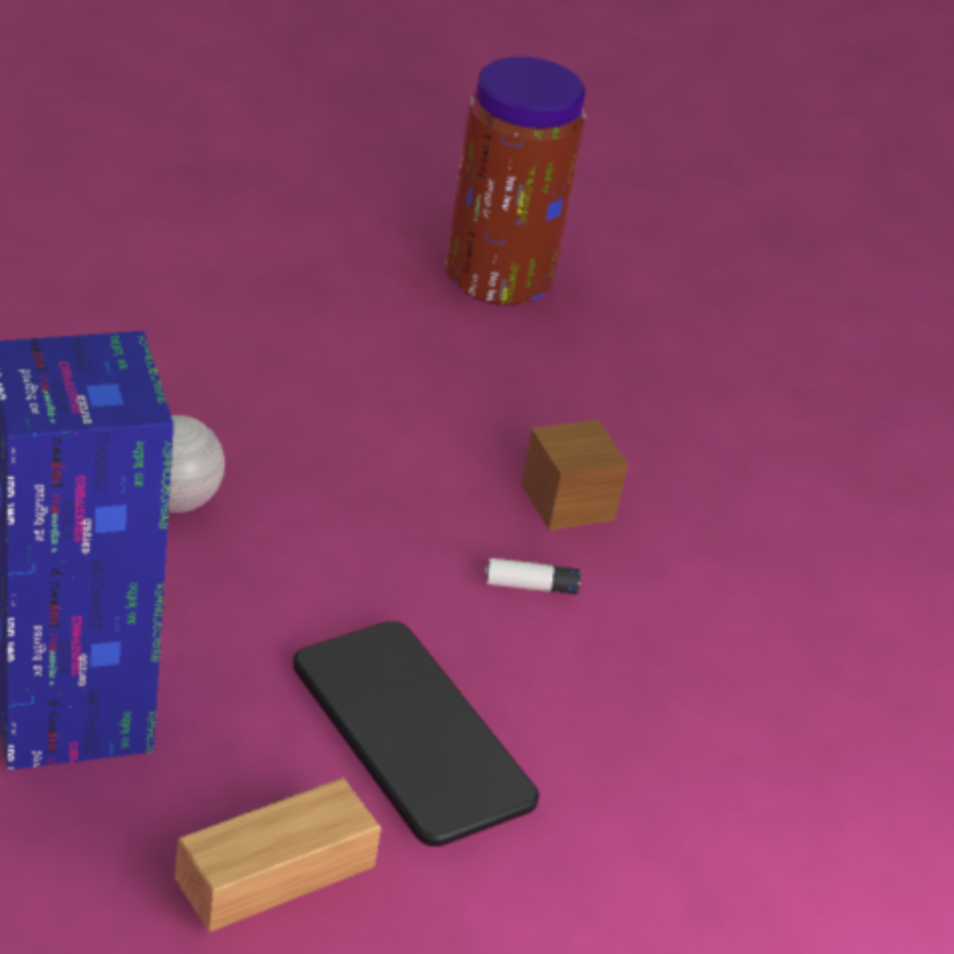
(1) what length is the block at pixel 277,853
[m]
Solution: ~0.092 m.
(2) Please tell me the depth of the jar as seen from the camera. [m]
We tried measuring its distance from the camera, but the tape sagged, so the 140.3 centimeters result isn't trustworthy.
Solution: ~1.304 m.
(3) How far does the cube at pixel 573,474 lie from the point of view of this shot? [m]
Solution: ~1.177 m.
